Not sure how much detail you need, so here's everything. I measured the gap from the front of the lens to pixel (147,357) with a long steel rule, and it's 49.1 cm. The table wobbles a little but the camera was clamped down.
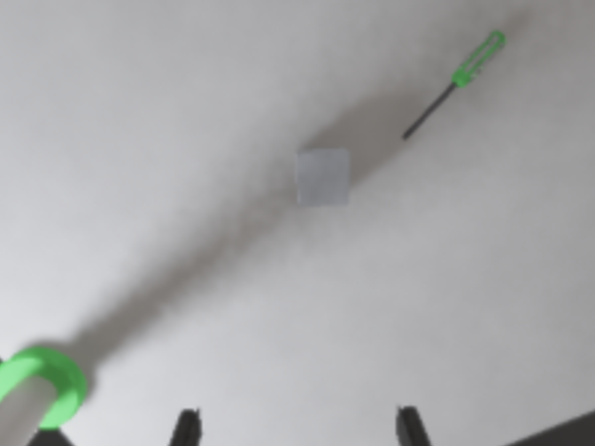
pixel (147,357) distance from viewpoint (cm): 49.1
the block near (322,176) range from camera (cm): 41.4
